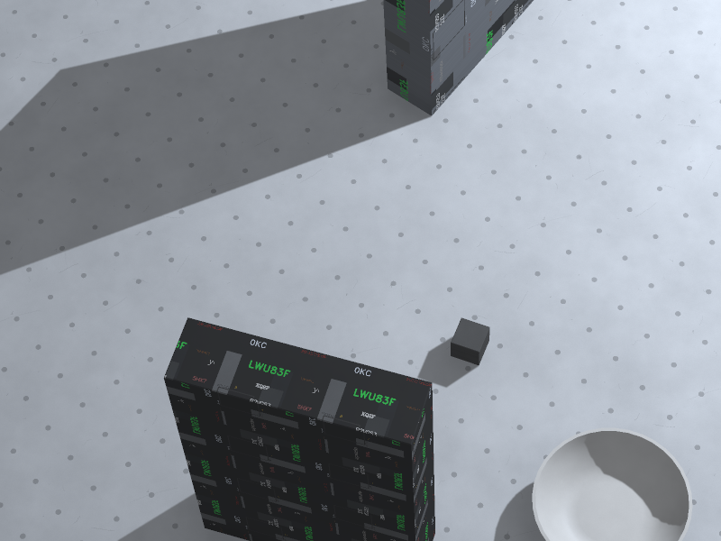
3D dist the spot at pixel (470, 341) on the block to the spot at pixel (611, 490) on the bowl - 0.19 m
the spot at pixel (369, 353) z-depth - 1.99 m
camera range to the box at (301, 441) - 1.67 m
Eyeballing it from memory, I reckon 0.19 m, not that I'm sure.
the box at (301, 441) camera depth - 1.67 m
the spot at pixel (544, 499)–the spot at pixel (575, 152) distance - 0.38 m
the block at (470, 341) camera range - 1.96 m
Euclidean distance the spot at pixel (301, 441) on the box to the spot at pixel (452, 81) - 0.57 m
